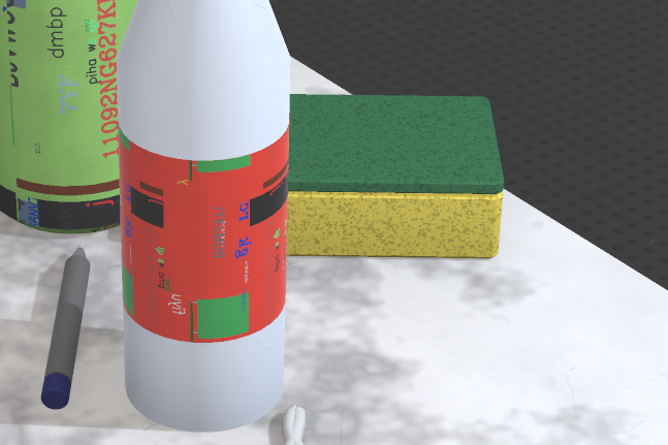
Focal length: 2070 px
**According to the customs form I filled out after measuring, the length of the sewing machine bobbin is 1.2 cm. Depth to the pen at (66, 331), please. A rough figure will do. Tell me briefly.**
It's roughly 79 cm from the lens.

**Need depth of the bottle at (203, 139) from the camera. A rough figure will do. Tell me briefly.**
The depth is 69 cm.

